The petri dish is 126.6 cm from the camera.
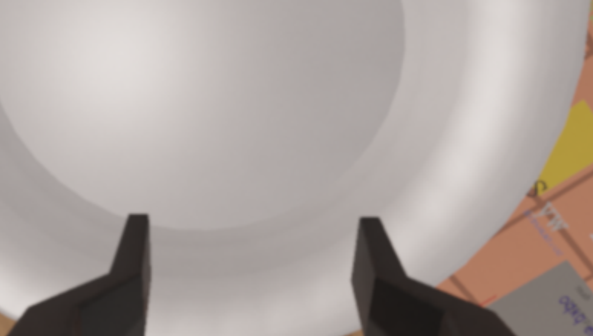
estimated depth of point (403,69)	26.8 cm.
